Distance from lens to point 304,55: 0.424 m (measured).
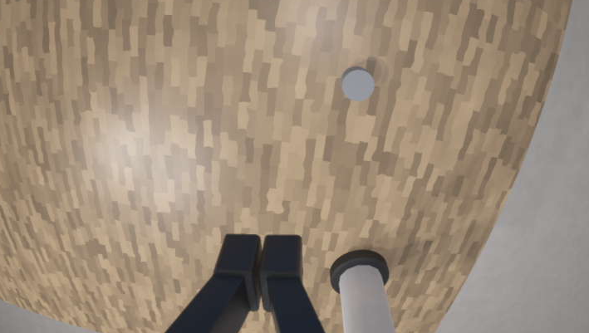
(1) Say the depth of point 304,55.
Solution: 0.424 m, going by the figure you gave.
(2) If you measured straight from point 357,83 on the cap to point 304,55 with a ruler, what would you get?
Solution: I get 0.076 m.
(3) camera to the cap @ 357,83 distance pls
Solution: That's 0.418 m.
